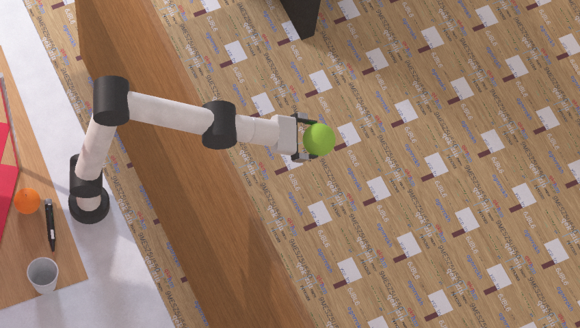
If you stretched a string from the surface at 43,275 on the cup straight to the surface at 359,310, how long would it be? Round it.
~1.2 m
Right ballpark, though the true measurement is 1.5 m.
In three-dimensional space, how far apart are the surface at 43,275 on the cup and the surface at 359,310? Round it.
1.5 m
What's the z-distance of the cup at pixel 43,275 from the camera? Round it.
~4.1 m
